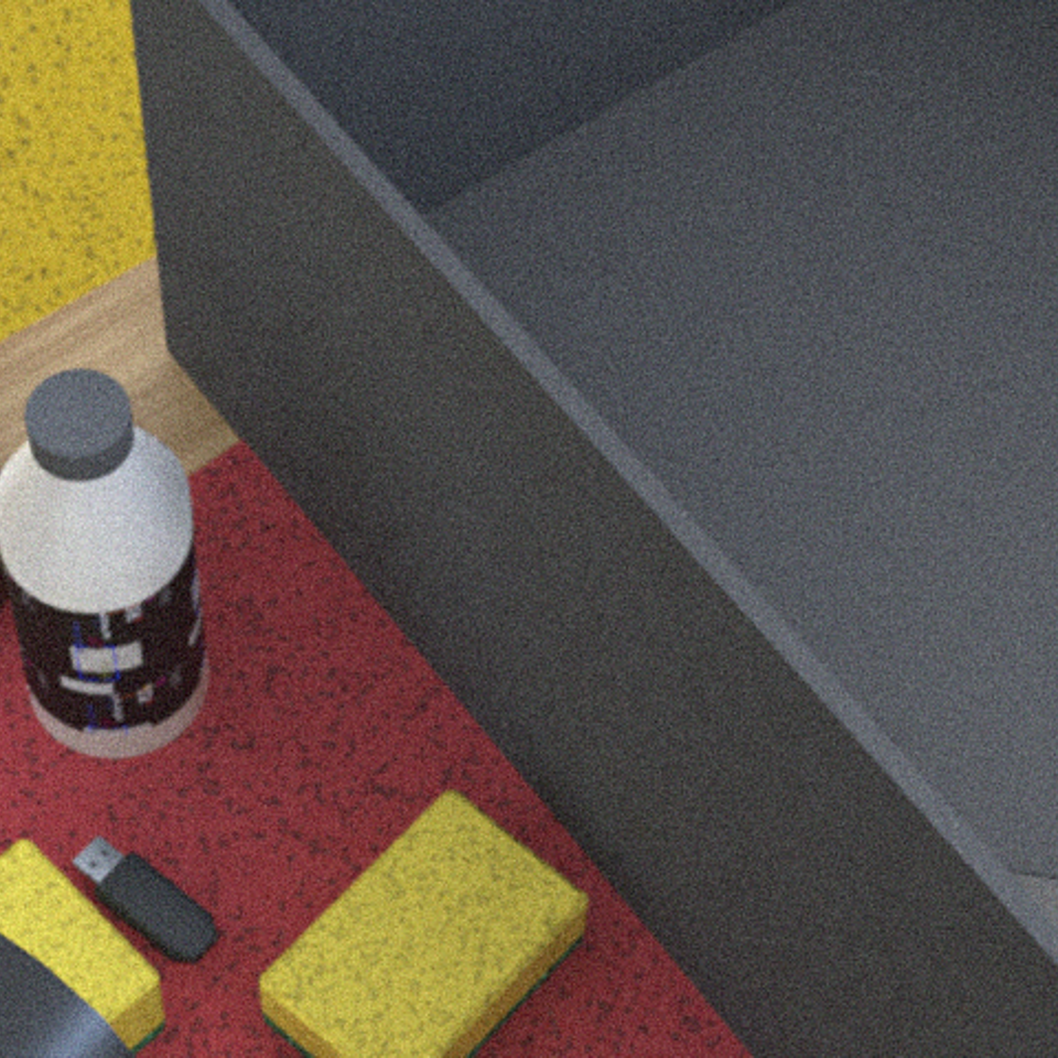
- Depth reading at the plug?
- 99.7 centimetres.
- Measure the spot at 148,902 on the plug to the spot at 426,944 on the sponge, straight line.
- 9 centimetres.
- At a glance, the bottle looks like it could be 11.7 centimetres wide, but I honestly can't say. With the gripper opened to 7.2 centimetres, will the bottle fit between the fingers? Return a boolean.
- True
